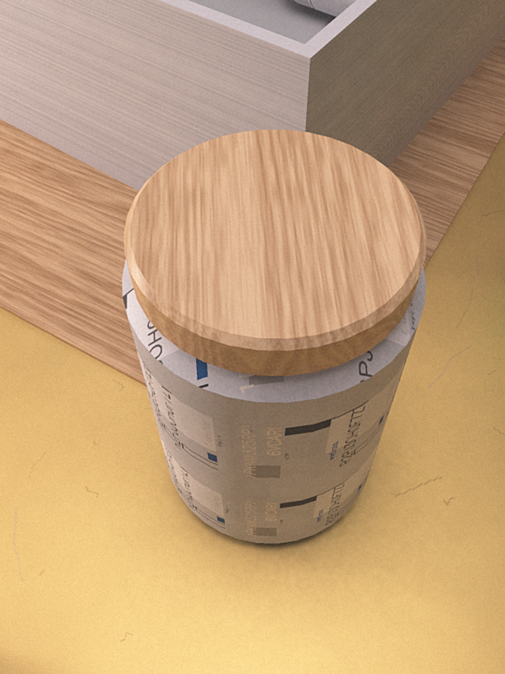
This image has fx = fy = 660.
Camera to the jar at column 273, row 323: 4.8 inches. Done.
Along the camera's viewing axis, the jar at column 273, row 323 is 4.8 inches out.
